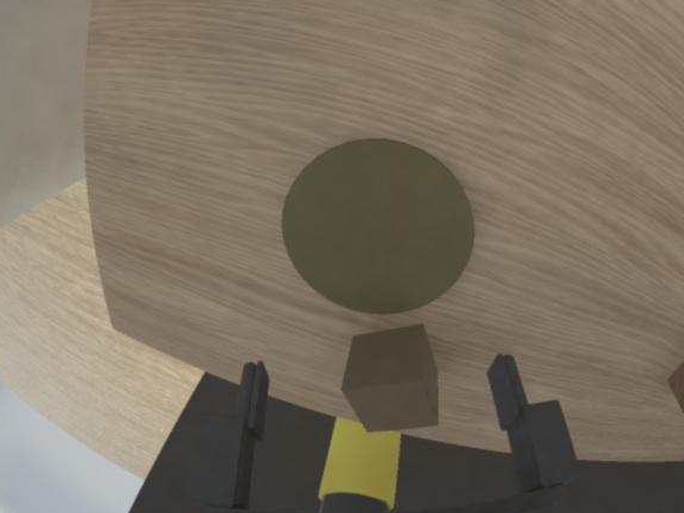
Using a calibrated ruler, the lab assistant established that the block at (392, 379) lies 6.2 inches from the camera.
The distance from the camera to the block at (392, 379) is 6.2 inches.
